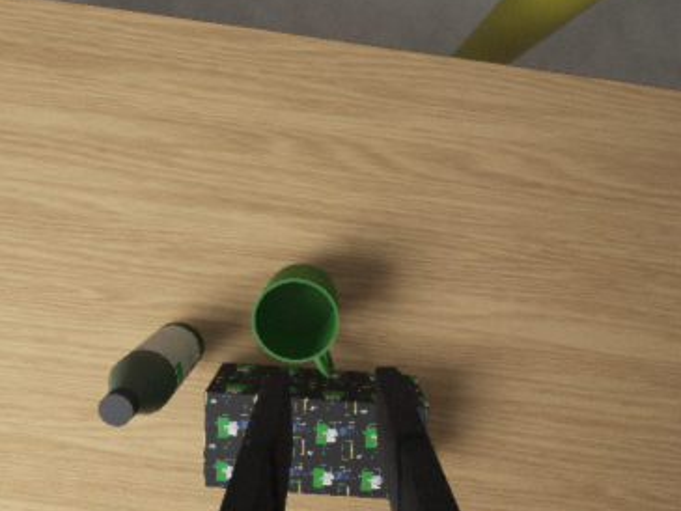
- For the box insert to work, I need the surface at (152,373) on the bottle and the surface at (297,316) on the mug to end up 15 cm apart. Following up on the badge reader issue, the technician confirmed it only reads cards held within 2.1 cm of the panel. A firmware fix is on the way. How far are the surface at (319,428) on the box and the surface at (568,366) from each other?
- 31 cm
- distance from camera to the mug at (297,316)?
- 47.8 cm
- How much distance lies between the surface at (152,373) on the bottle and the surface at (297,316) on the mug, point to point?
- 16.9 cm
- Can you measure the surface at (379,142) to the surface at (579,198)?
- 23.2 cm
